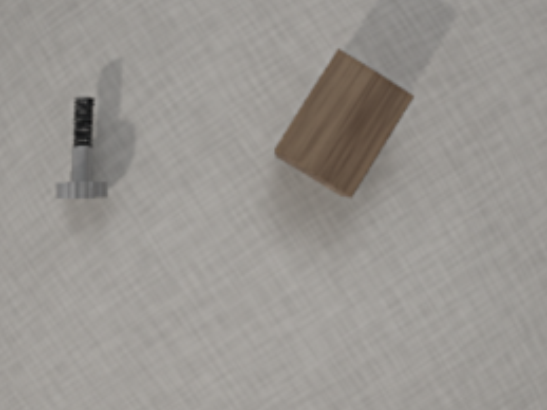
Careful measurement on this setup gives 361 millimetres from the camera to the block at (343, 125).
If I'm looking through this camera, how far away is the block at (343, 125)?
361 millimetres
